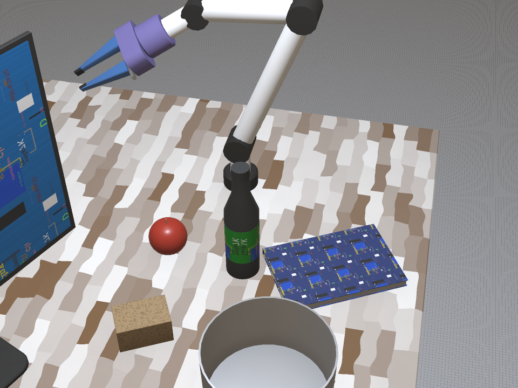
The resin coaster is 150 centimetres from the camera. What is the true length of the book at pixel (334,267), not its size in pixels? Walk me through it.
Depth ≈ 134.4 cm
Endpoints: (274, 281), (392, 255)
Apparent size = sqrt((392 - 274)^2 + (281 - 255)^2) = 121 px
Focal length ≈ 760 px
Real size = depth * apparent size / focal length = 134.4 * 121 / 760 = 21.4 cm
